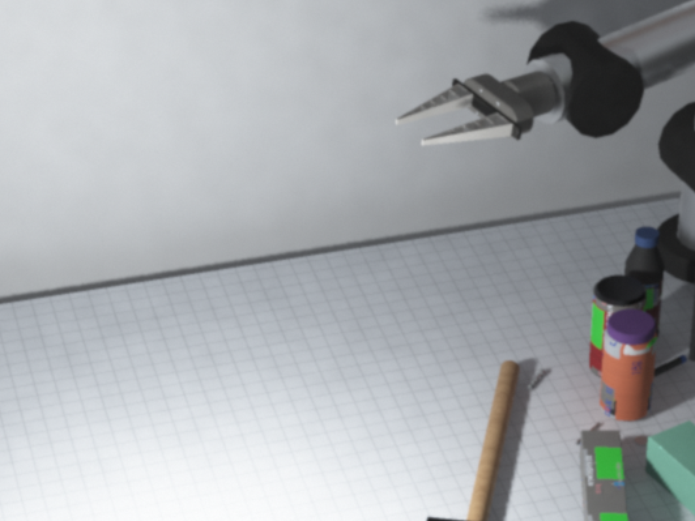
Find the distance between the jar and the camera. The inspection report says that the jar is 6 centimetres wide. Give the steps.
True span = 6.0 cm (given)
Edge pixels: (602, 363), (654, 367)
Apparent span = sqrt((654 - 602)^2 + (367 - 363)^2) = 52 px
Focal length ≈ 2250 px
Depth = focal length * true span / apparent span = 2250 * 6.0 / 52 = 259.6 cm
